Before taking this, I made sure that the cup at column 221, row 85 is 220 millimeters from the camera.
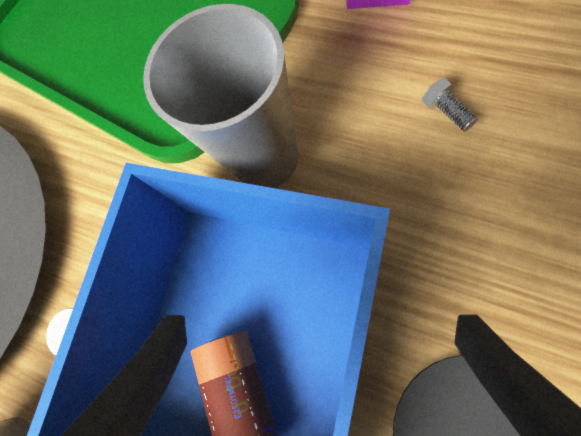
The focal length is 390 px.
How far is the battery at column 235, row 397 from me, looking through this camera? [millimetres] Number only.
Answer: 194
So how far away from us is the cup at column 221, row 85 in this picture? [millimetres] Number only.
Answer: 220
